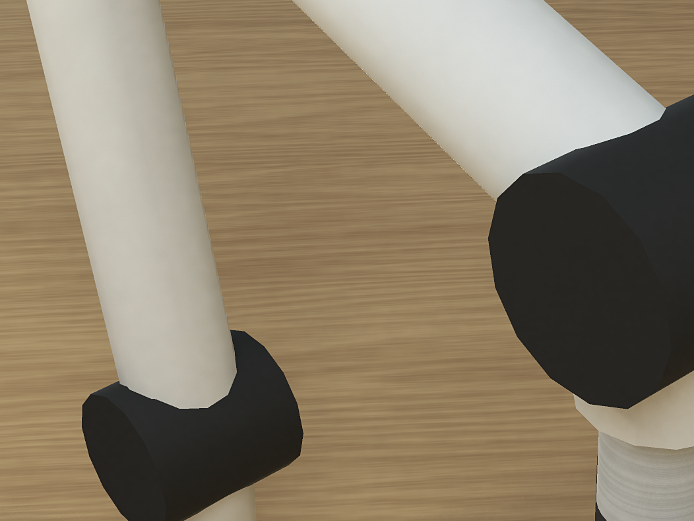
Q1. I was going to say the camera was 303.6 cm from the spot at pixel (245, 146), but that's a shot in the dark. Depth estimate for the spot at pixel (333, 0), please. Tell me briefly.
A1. Relative to the camera, the spot at pixel (333, 0) sits at a depth of 71.4 cm.

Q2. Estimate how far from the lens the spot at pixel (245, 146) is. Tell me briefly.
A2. The spot at pixel (245, 146) is at a depth of 170.1 cm.

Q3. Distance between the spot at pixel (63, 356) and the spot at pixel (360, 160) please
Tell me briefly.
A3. Going straight from the spot at pixel (63, 356) to the spot at pixel (360, 160) covers 38.6 cm.

